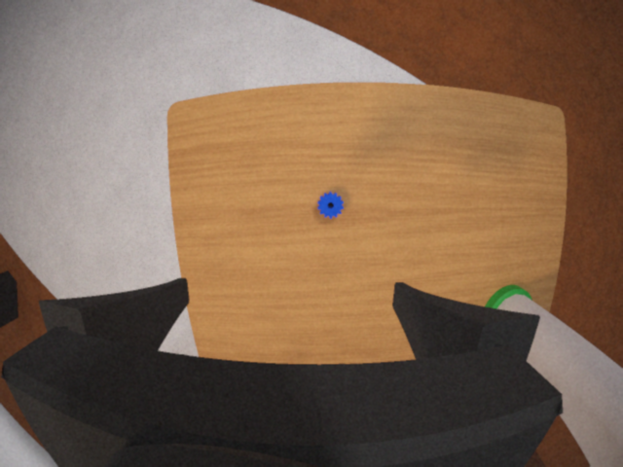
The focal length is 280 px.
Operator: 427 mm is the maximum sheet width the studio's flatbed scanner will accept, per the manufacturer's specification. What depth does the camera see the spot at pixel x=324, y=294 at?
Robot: 362 mm
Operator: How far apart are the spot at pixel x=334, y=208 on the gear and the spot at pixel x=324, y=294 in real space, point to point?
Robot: 115 mm
